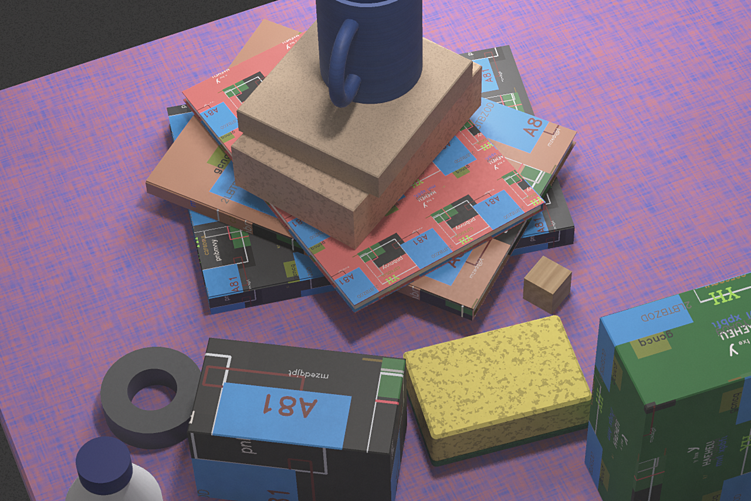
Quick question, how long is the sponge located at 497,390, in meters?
Approximately 0.11 m.
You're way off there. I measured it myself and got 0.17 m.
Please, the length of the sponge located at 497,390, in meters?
0.17 m.
